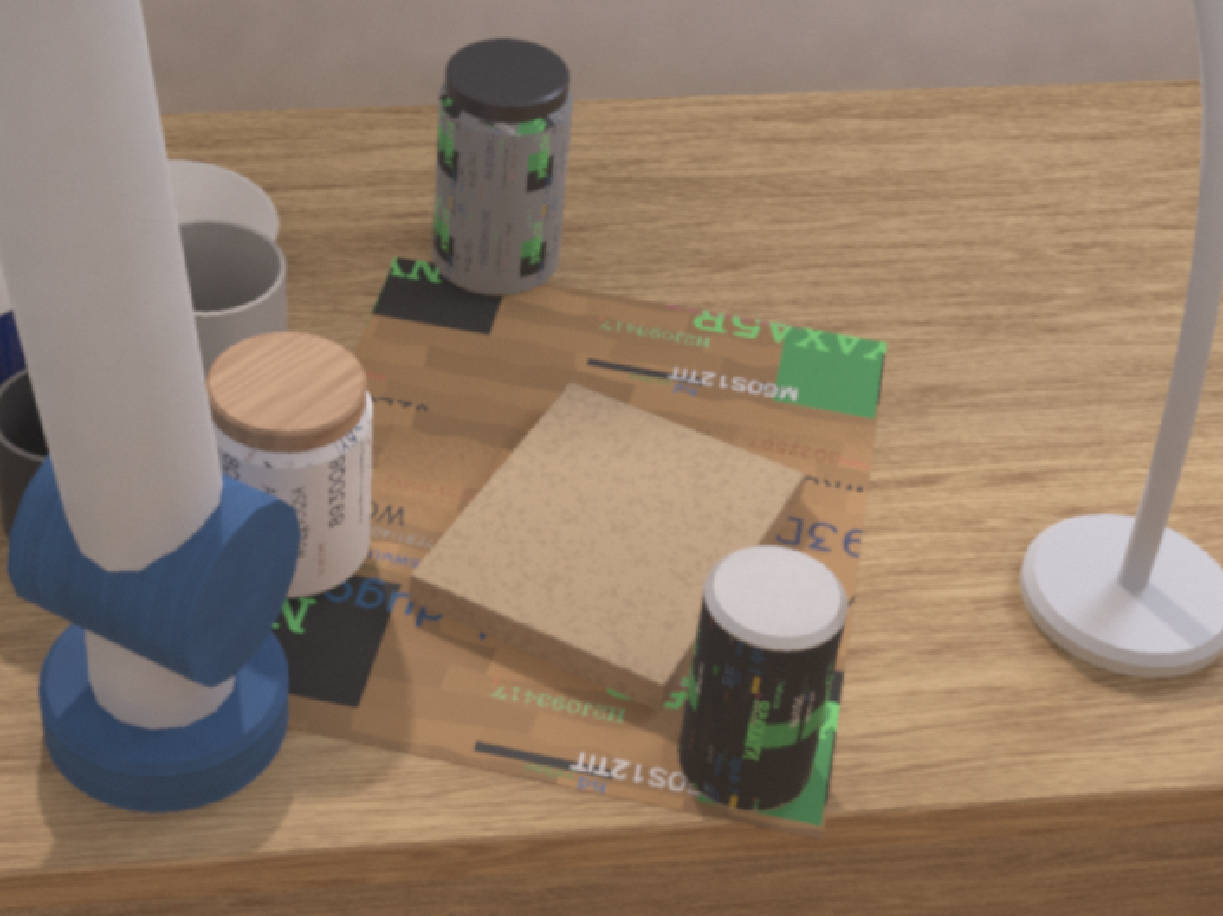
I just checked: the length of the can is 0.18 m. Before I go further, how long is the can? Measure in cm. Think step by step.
Actual span = 18.0 cm (as stated)
Answer: 18.0 cm
